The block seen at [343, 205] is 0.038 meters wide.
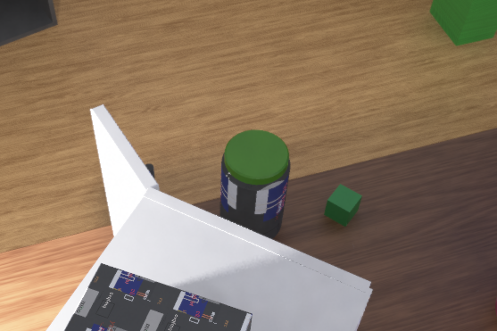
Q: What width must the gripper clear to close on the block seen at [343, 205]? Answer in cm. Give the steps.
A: Real size ≈ 3.8 cm (given)
So the width is 3.8 cm.
